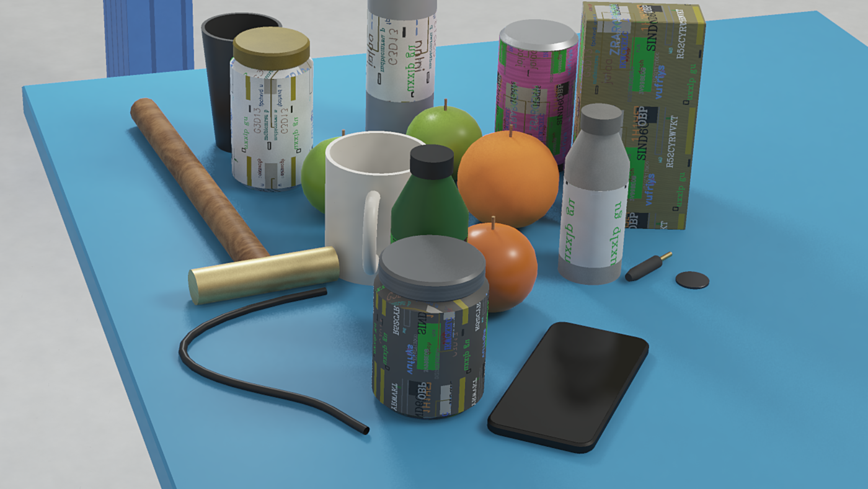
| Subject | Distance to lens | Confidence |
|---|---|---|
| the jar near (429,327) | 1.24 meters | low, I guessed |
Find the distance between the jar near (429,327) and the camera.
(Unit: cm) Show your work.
Physical size ≈ 12.3 cm
Endpoints: (428, 419), (432, 235)
Size in the image = √((432 - 428)² + (419 - 235)²) = 184 px
Focal length ≈ 1940 px
Depth = focal length · physical size / size in the image = 1940 · 12.3 / 184 = 129.7 cm
